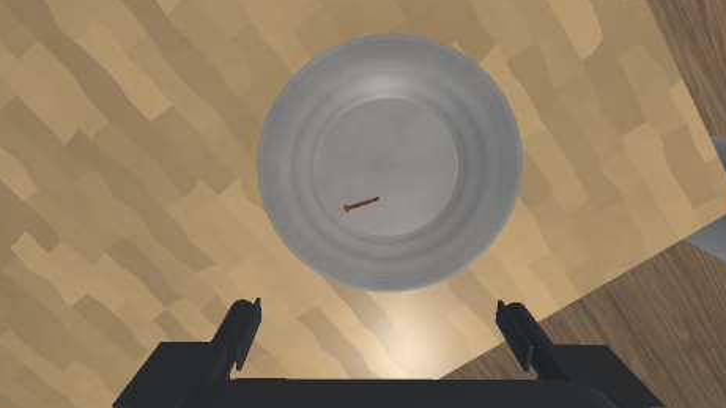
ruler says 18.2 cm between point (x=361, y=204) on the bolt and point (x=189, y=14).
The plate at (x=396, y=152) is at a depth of 30 cm.
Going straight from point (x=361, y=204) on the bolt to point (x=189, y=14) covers 18.2 cm.
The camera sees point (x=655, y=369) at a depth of 129.6 cm.
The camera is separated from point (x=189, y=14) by 27.5 cm.
